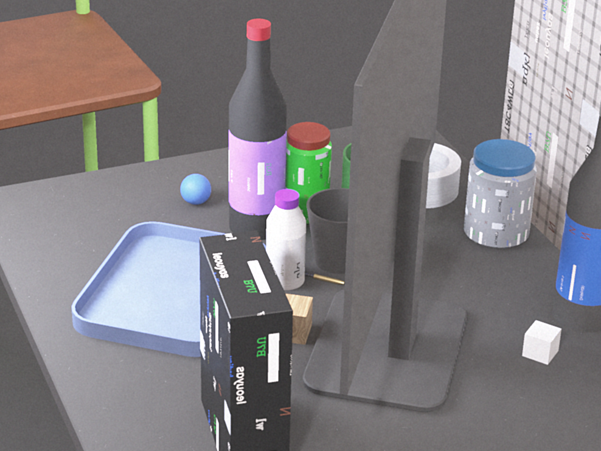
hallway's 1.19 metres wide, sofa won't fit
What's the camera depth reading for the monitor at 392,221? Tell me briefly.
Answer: 1.7 metres.
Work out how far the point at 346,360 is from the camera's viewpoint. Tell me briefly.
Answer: 1.52 metres, roughly.
